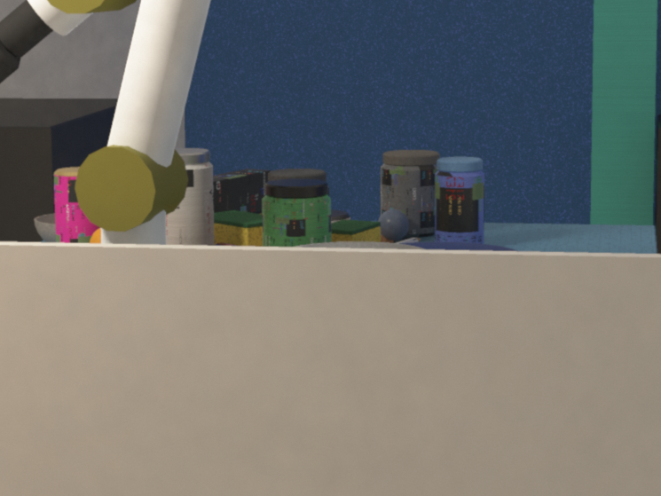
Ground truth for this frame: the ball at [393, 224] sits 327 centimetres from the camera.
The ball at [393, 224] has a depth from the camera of 327 centimetres.
